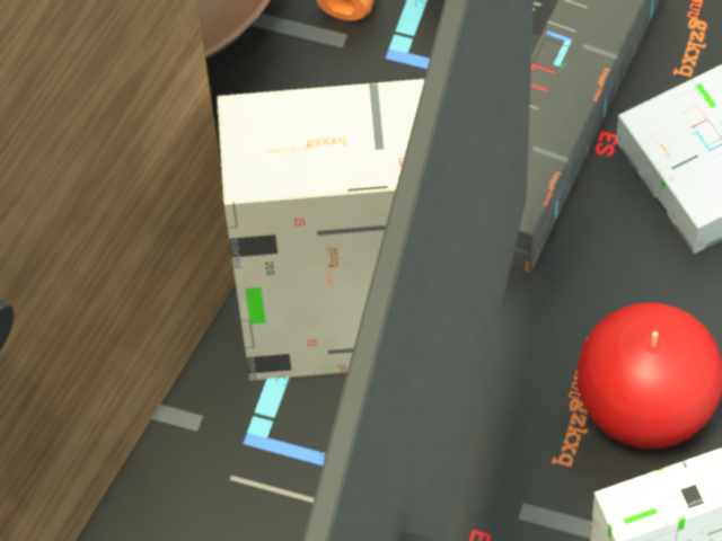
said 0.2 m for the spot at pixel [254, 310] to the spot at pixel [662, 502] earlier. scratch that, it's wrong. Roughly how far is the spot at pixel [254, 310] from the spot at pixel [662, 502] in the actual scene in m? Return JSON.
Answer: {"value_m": 0.22}
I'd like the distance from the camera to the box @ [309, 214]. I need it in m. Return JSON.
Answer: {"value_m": 1.29}
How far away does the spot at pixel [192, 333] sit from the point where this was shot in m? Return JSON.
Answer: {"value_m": 1.42}
